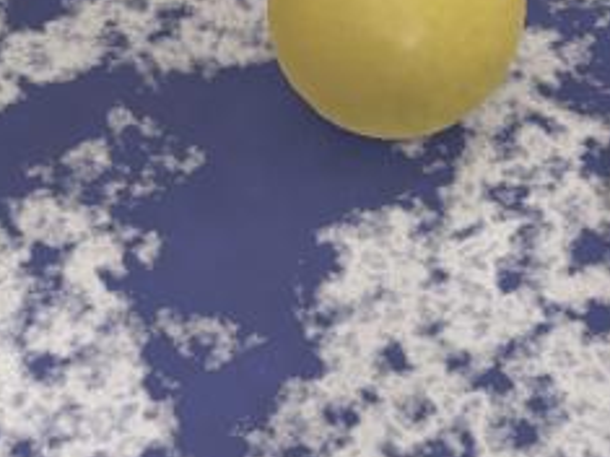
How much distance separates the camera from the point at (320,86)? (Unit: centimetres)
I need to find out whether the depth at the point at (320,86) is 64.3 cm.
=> 22.7
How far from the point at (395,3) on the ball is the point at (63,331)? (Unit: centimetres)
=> 9.7
